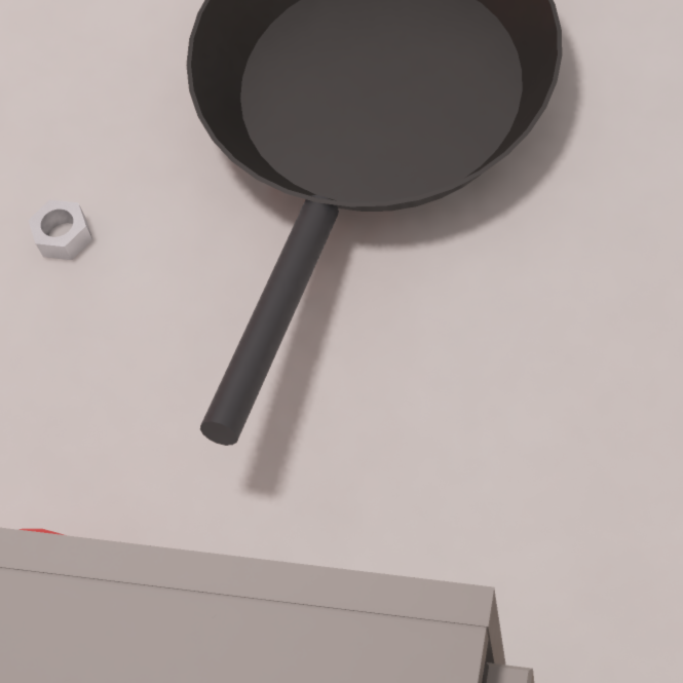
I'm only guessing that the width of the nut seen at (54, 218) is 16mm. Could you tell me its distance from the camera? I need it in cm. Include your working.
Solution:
Actual span ~ 3.3 cm
Endpoints: (33, 238), (86, 221)
Span in pixels = sqrt((86 - 33)**2 + (238 - 221)**2) = 56 px
Focal length ~ 1640 px
Depth = focal length * actual span / span in pixels = 1640 * 3.3 / 56 = 96.6 cm
